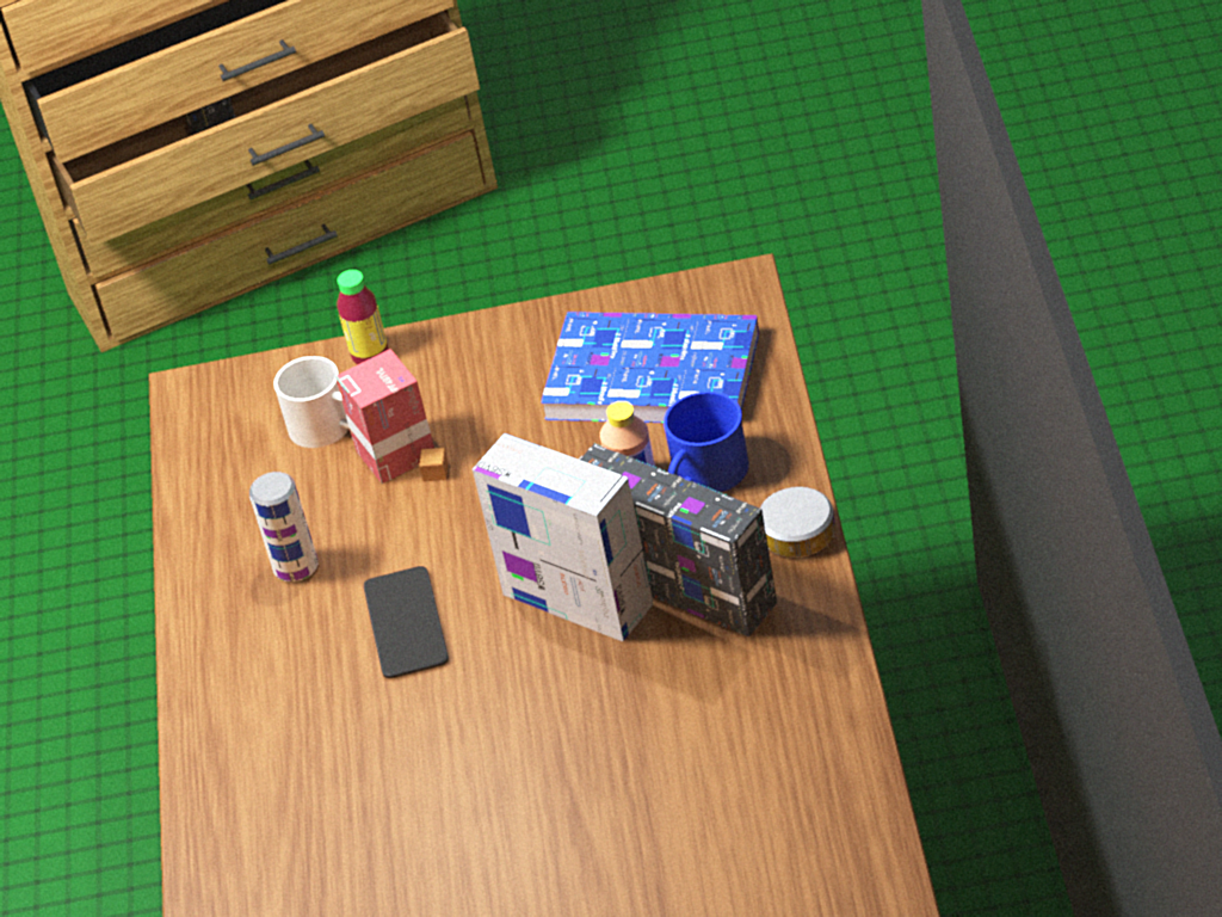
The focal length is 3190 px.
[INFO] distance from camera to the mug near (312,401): 3.8m
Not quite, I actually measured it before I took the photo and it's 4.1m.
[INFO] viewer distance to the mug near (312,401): 4.1m
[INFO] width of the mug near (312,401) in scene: 0.08m
